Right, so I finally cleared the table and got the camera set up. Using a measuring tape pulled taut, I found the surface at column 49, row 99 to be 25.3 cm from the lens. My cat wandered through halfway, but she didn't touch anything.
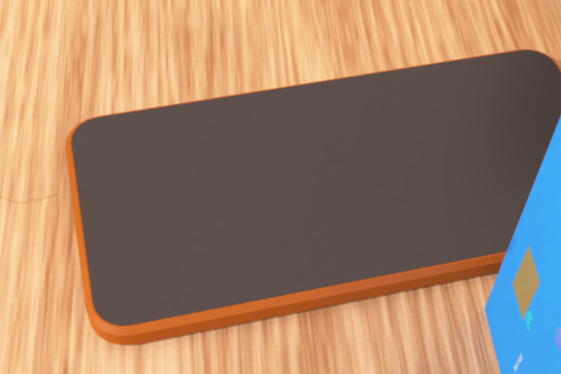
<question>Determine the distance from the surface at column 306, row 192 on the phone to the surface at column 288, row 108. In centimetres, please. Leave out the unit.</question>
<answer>2.9</answer>
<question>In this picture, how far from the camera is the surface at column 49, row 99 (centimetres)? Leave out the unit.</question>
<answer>25.3</answer>
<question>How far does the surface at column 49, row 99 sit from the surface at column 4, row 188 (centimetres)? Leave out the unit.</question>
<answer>3.2</answer>
